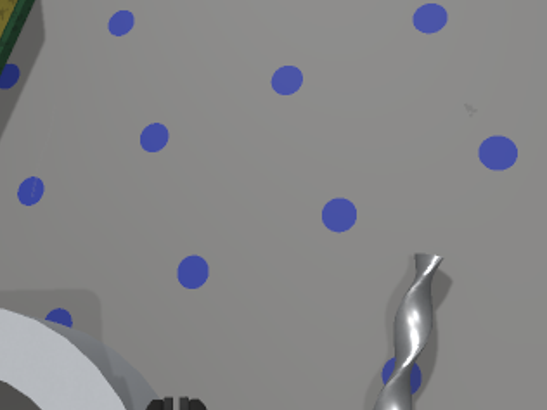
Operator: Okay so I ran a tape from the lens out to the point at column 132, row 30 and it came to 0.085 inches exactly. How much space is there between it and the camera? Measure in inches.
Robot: Roughly 8.6 inches. The 0.085 inches figure must have the wrong number or unit.
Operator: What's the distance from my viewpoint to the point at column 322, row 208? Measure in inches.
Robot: That's 7.6 inches.
